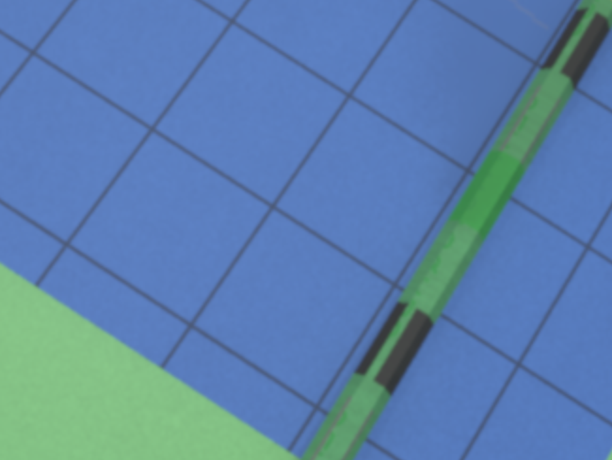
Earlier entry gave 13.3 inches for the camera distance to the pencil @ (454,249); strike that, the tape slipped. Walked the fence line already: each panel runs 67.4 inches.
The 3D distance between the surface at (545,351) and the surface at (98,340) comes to 3.1 inches.
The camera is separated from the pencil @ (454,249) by 8.8 inches.
